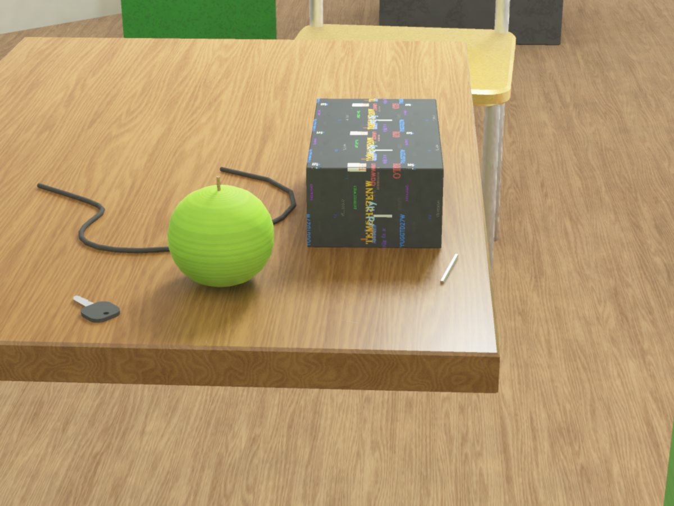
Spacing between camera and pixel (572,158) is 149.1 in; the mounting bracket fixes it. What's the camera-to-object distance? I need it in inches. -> 149.1
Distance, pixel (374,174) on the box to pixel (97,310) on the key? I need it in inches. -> 10.1
